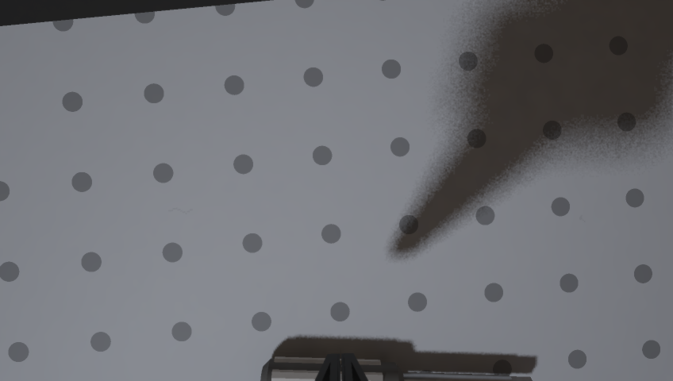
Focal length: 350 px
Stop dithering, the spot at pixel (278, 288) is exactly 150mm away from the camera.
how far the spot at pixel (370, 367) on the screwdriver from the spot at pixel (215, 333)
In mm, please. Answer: about 66mm
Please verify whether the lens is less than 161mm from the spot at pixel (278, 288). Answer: yes
